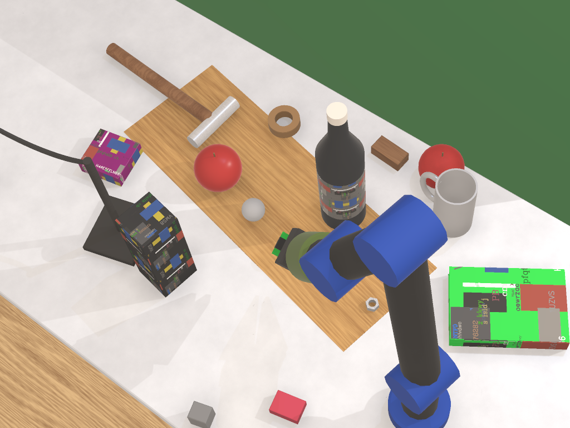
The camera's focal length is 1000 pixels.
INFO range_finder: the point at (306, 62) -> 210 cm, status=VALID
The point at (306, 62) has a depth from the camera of 210 cm.
